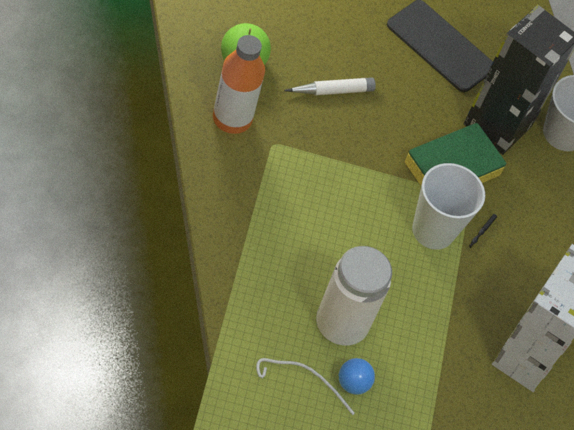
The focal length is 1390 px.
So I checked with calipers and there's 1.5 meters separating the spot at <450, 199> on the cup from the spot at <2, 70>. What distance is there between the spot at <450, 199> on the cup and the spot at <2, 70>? 1.5 meters
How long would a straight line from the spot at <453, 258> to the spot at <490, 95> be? 0.29 meters
